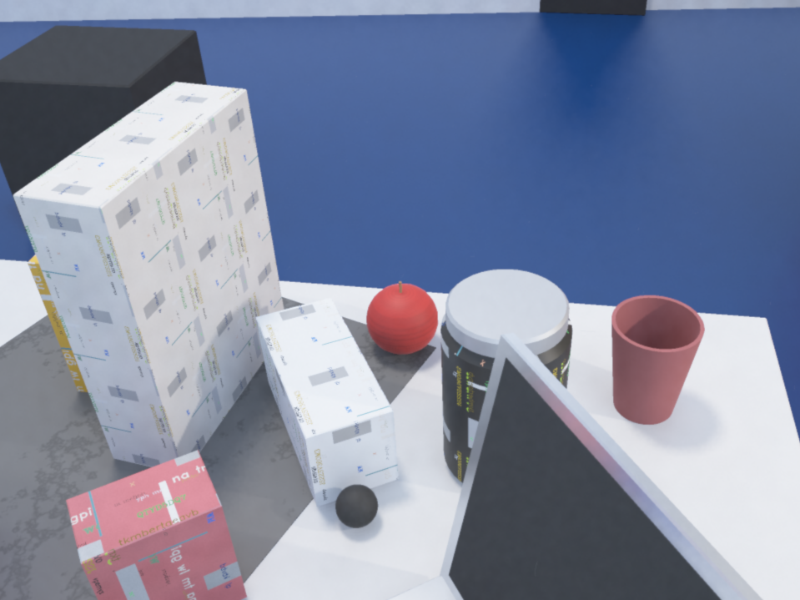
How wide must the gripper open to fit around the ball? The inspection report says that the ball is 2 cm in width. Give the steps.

True size ≈ 2.0 cm (given)
There's nothing to calculate: the width is 2.0 cm.
